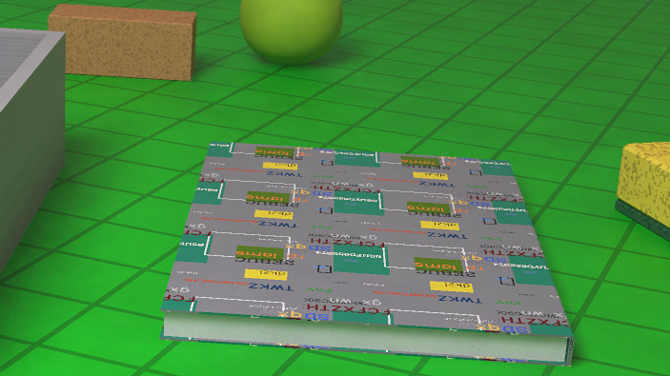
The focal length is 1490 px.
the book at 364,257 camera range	683 mm
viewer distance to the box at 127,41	1020 mm
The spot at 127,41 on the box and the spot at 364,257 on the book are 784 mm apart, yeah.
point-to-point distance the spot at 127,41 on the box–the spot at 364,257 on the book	784 mm
